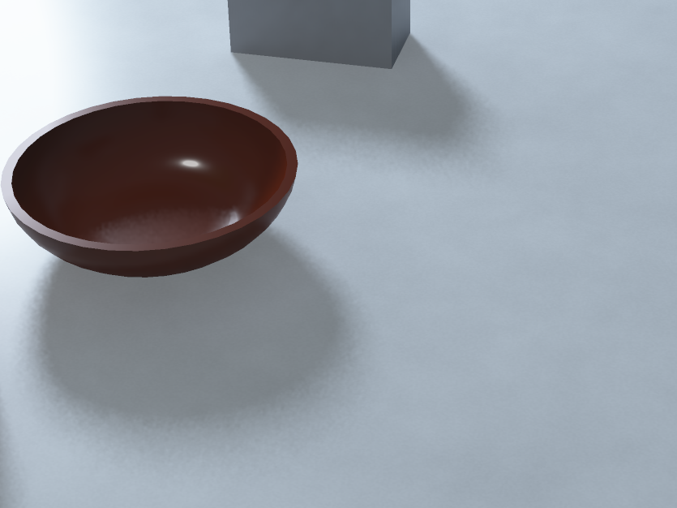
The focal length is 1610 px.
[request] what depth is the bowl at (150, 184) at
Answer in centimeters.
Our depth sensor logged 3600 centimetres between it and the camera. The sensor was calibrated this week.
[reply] About 47.4 centimetres, going by the photo. Is 3600 centimetres a typo?
